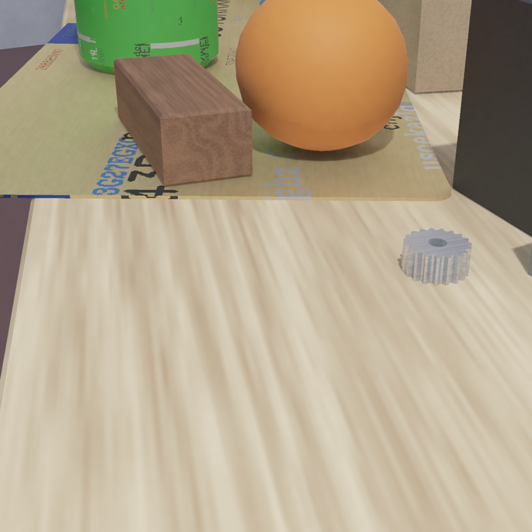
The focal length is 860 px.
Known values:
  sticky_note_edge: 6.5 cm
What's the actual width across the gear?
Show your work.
Distance ≈ 30.3 cm
Opposite edges: (402, 254), (469, 259)
Size in the image = sqrt((469 - 402)^2 + (259 - 254)^2) = 67 px
True size = distance * size in the image / focal length = 30.3 * 67 / 860 = 2.4 cm
